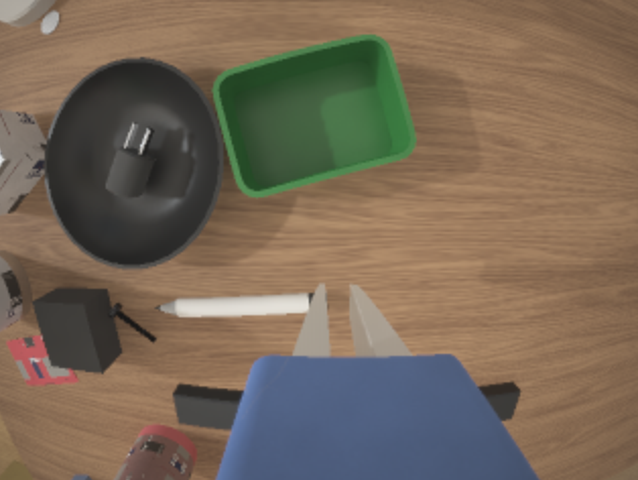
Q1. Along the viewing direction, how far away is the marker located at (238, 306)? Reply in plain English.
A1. Approximately 242 millimeters.

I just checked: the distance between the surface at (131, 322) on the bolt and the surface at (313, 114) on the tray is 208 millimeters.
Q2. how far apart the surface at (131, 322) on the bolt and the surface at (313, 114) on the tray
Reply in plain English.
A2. It comes to 208 millimeters.

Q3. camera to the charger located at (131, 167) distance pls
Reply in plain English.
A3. The camera is 200 millimeters from the charger located at (131, 167).

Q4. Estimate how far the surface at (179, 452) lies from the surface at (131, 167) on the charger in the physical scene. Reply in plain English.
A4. Straight line: 240 millimeters.

